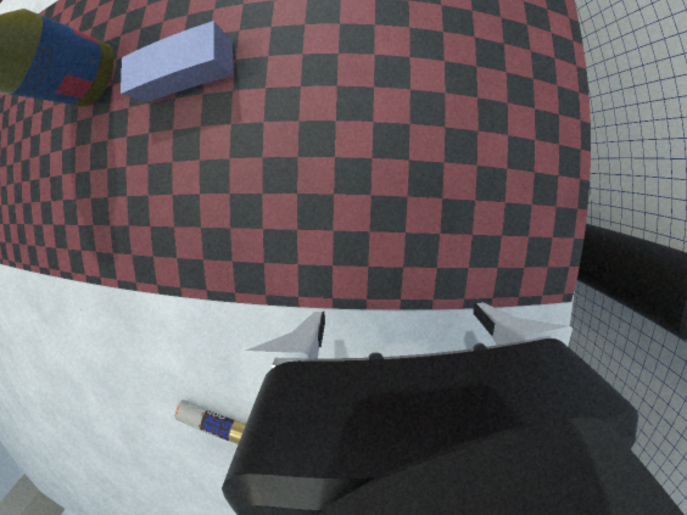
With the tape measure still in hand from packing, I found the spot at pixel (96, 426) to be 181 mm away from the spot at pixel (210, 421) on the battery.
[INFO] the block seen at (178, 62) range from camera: 101 mm
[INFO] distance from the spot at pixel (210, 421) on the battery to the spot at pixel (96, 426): 181 mm
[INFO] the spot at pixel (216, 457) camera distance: 195 mm
